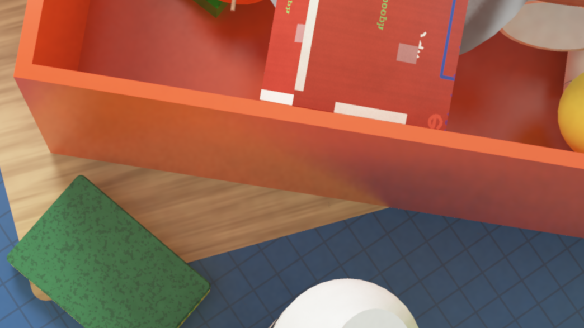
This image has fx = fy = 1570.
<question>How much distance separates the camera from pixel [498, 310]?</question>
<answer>The distance from the camera to pixel [498, 310] is 38.6 inches.</answer>
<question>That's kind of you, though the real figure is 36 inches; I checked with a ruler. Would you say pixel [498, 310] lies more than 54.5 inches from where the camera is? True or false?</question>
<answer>false</answer>
